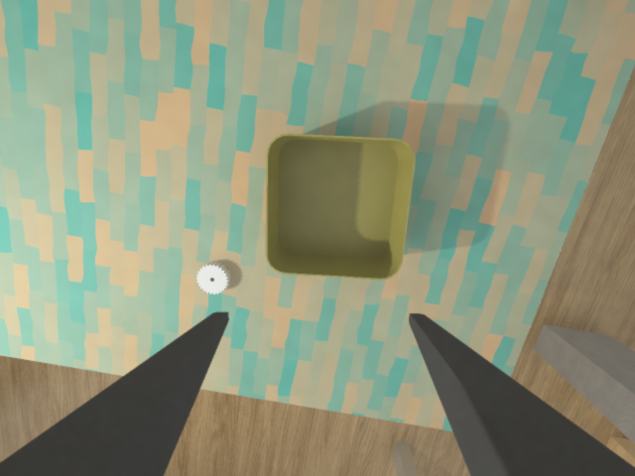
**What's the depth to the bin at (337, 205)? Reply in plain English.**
The bin at (337, 205) has a depth from the camera of 475mm.

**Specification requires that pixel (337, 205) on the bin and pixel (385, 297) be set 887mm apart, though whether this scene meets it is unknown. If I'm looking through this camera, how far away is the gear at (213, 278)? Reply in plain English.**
Relative to the camera, the gear at (213, 278) sits at a depth of 500mm.

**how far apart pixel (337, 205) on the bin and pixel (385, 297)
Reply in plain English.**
Between pixel (337, 205) on the bin and pixel (385, 297), the distance is 180mm.

